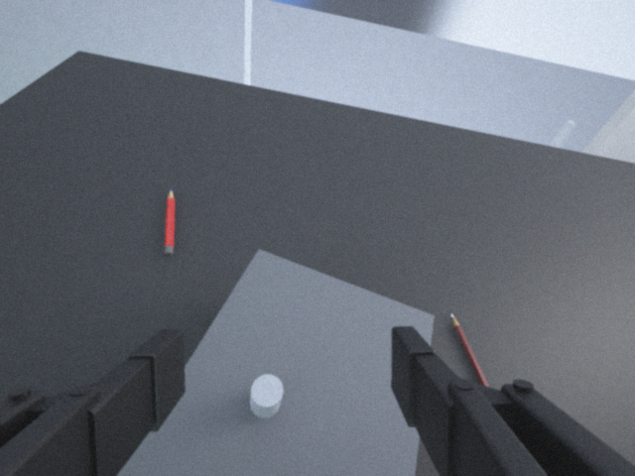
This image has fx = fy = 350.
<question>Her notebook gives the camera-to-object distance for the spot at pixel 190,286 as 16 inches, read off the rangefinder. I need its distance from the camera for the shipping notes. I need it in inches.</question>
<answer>16 inches</answer>
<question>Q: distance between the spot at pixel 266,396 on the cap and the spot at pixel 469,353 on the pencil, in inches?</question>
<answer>approx. 10.6 inches</answer>
